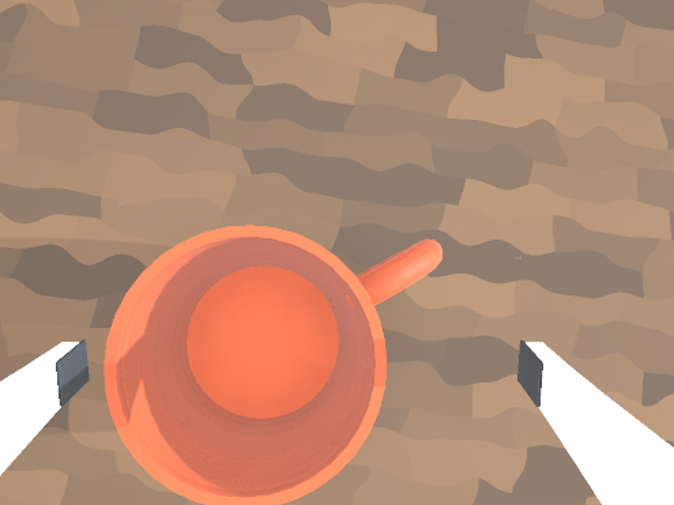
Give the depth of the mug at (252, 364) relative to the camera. 25.9 cm
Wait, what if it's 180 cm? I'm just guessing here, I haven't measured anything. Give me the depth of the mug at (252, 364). 25.9 cm
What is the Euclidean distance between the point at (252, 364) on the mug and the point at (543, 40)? 21.2 cm
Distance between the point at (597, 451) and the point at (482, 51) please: 22.7 cm
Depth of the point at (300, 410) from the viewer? 25.3 cm
